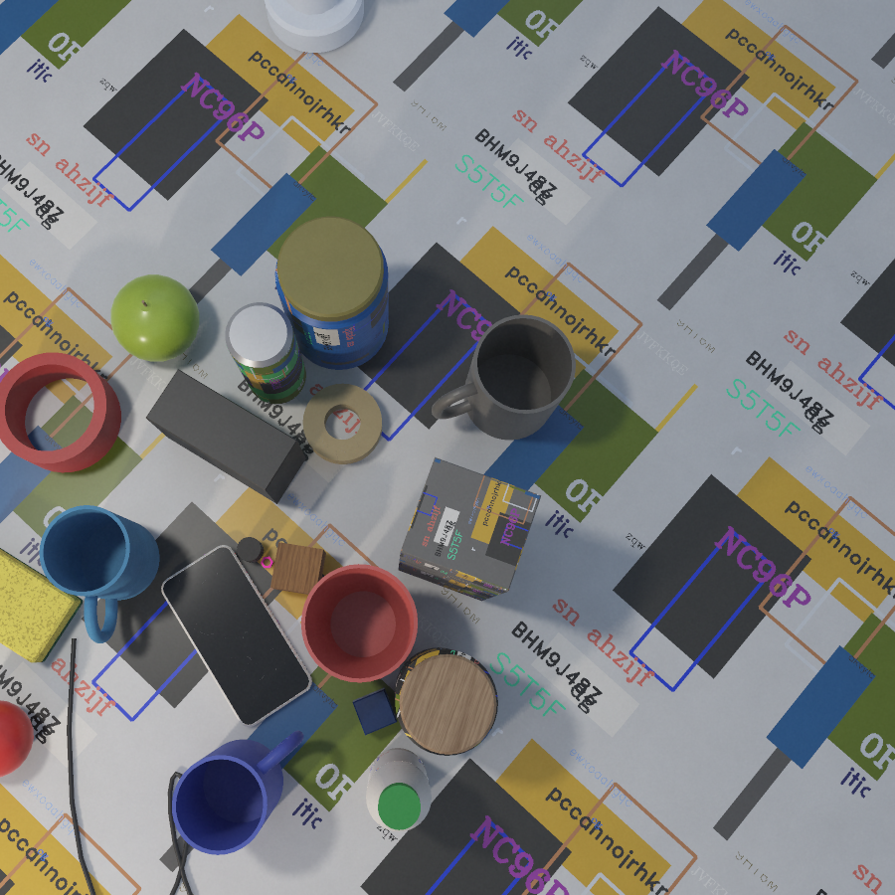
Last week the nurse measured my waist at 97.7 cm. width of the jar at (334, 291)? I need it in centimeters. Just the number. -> 8.6
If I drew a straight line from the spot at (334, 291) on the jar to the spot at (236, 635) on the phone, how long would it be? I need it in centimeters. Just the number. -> 30.9
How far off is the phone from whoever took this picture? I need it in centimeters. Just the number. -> 86.2
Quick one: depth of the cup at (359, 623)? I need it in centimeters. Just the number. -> 86.8
